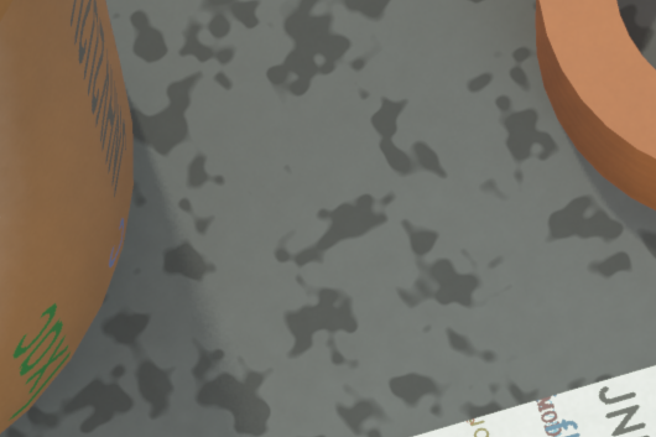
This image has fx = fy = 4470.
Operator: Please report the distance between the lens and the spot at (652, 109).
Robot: 0.502 m
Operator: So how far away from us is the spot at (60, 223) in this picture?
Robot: 0.471 m
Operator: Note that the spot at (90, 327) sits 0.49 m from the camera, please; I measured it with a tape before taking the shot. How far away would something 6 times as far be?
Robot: 2.94 m
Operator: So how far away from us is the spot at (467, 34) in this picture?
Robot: 0.498 m
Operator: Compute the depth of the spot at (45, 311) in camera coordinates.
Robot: 0.461 m
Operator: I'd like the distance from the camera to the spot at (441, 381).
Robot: 0.487 m
